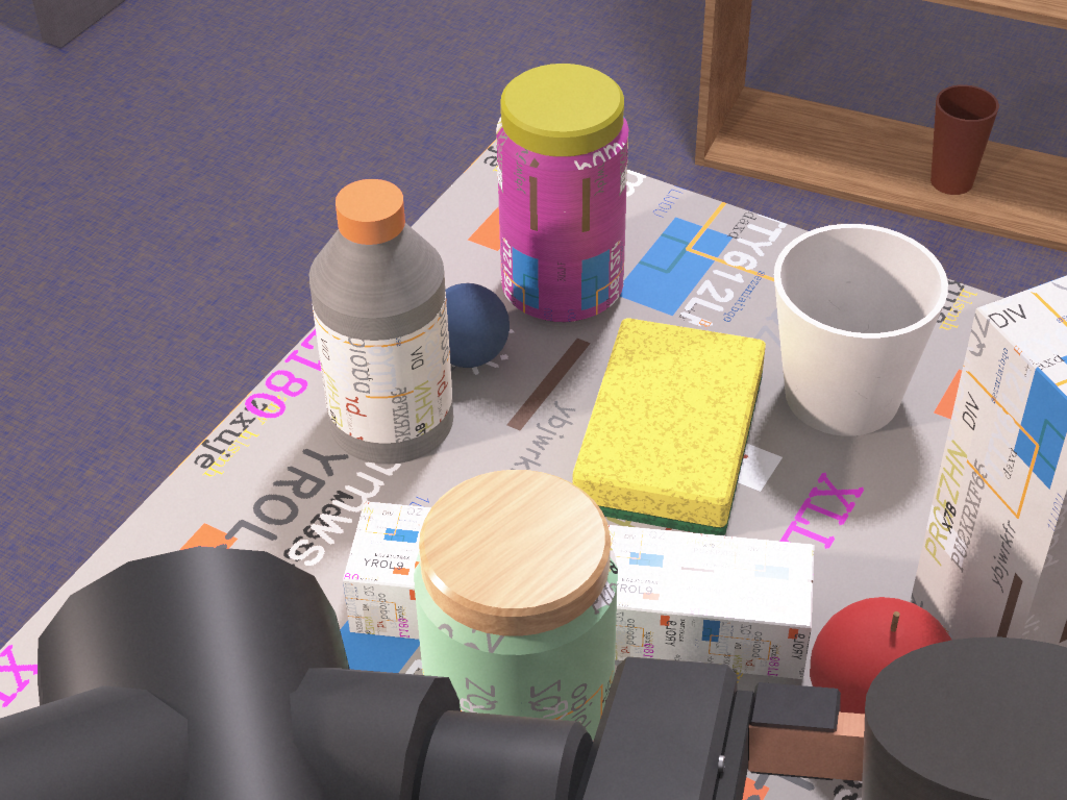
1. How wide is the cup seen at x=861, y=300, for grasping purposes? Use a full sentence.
The span of the cup seen at x=861, y=300 from edge to edge is 2.9 inches.
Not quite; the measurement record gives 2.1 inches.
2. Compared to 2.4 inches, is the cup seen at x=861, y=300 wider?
no
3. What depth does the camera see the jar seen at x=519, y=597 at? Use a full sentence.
The jar seen at x=519, y=597 is at a depth of 17.3 inches.
